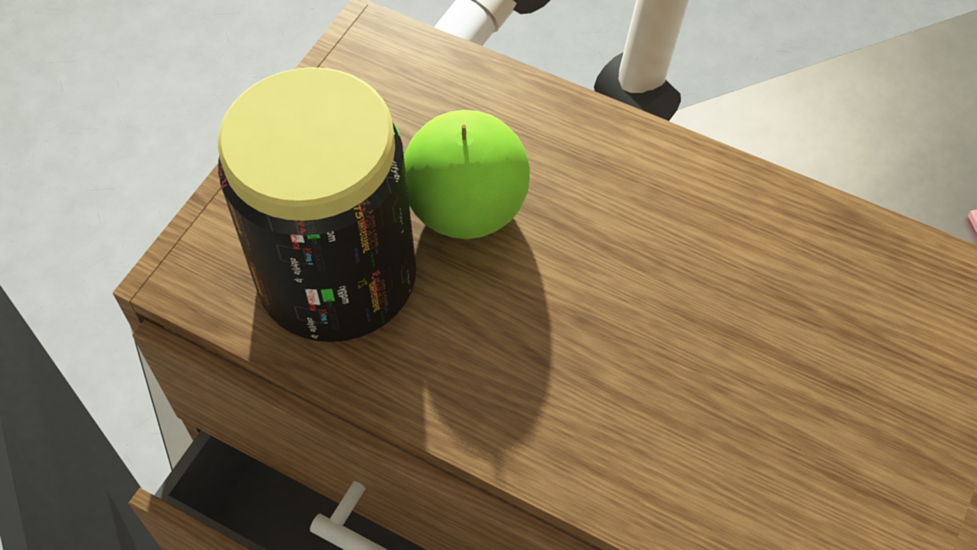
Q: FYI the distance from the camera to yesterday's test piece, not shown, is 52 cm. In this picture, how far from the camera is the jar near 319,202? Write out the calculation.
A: True size ~ 8.5 cm
Opposite edges: (237, 233), (406, 175)
Size in the image = sqrt((406 - 237)**2 + (233 - 175)**2) = 179 px
Focal length ~ 1190 px
Distance from the camera = focal length * true size / size in the image = 1190 * 8.5 / 179 = 56.5 cm
